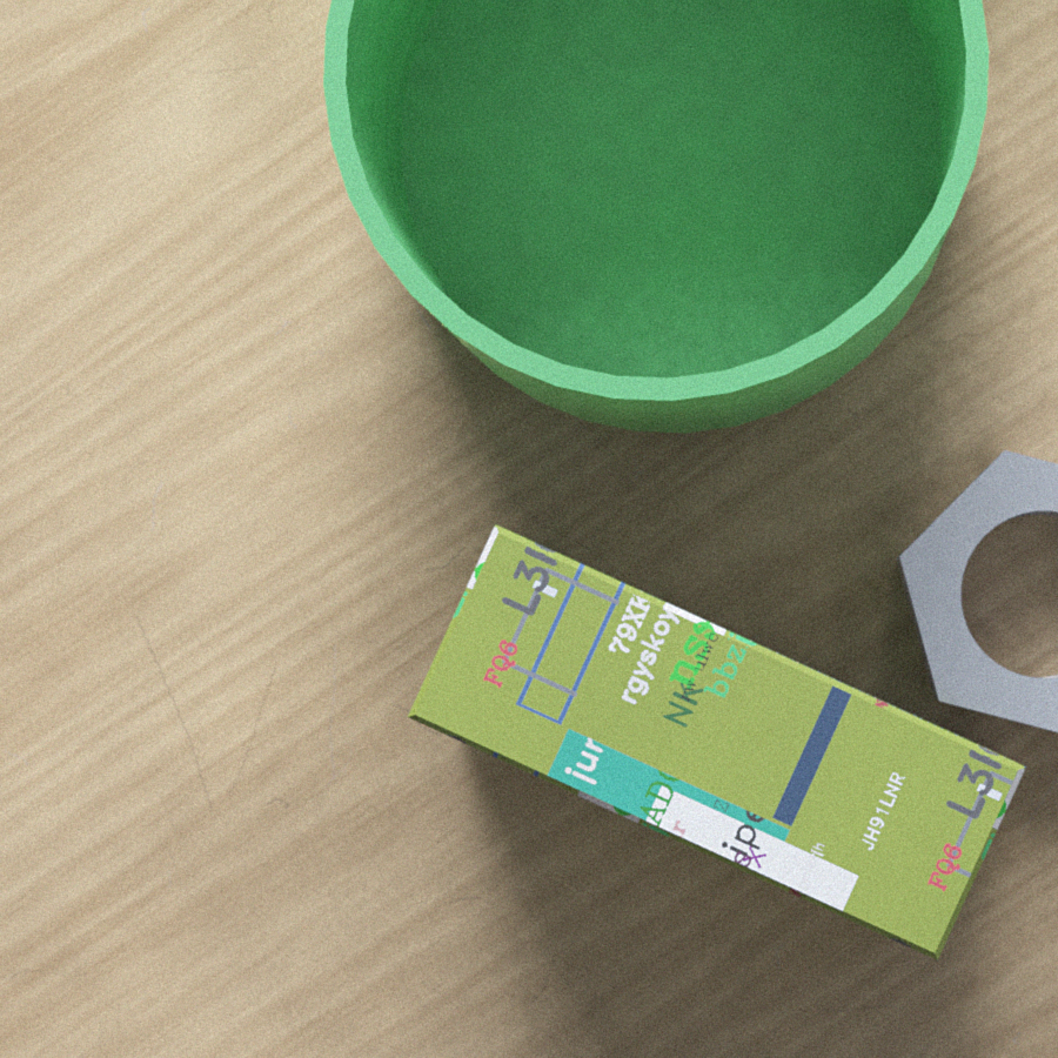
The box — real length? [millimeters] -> roughly 78 mm
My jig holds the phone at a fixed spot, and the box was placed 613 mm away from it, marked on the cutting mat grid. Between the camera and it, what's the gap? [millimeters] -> 613 mm
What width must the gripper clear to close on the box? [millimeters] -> roughly 29 mm
